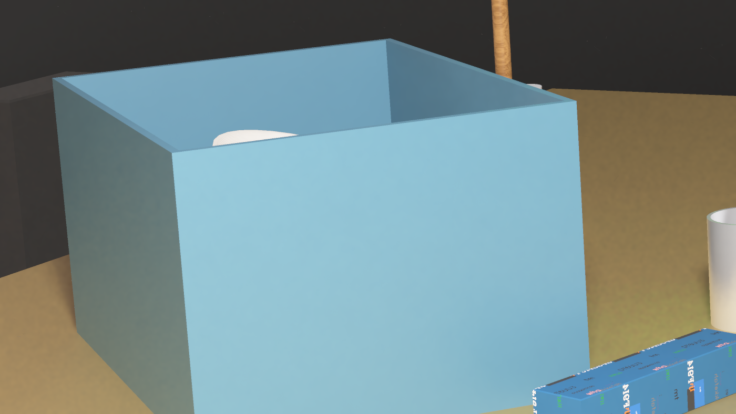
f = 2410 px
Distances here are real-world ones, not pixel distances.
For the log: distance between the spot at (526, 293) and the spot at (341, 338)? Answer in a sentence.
Between the spot at (526, 293) and the spot at (341, 338), the distance is 0.14 m.
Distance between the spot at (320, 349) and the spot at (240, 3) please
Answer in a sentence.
In the real scene, the spot at (320, 349) and the spot at (240, 3) are separated by 4.36 m, point to point.
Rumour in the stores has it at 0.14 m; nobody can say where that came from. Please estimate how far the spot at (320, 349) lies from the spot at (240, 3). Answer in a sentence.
As the crow flies, the spot at (320, 349) to the spot at (240, 3) is 4.36 m.
